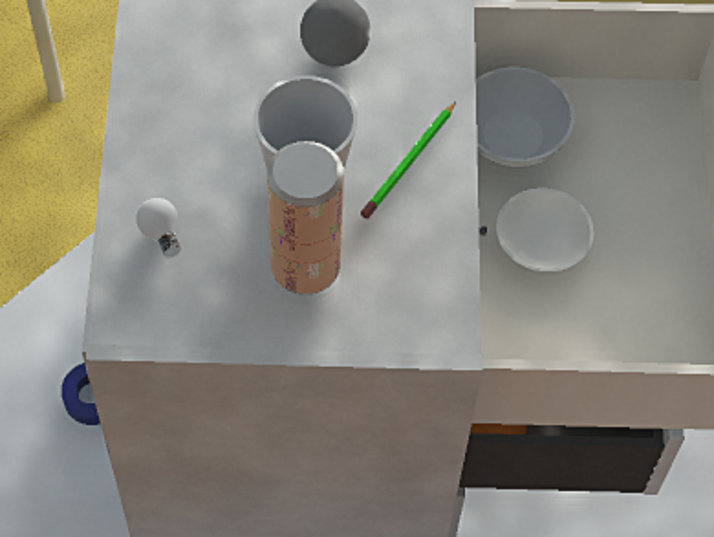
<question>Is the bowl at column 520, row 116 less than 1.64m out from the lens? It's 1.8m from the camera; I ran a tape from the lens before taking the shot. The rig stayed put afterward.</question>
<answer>Nope.</answer>
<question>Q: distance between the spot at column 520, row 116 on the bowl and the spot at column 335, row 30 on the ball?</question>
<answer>0.3m.</answer>
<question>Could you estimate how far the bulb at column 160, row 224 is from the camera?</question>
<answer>1.5m.</answer>
